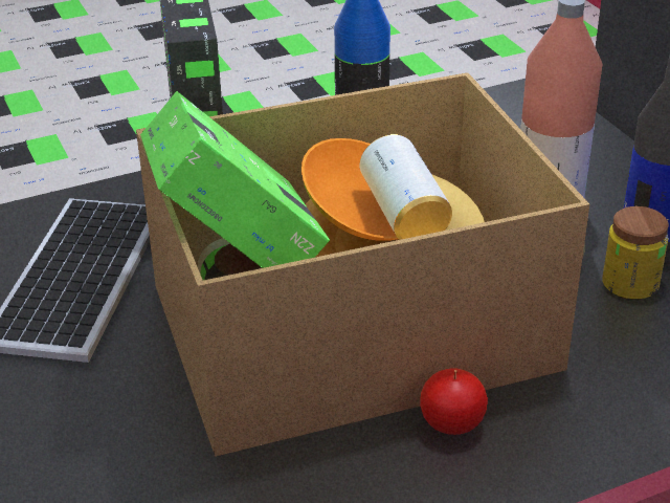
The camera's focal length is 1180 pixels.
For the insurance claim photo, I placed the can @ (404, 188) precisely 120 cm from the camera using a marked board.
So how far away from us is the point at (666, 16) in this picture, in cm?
165.8
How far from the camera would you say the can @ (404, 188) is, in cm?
120
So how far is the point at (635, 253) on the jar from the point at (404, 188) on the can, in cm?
29.3
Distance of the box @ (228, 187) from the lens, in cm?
107.8
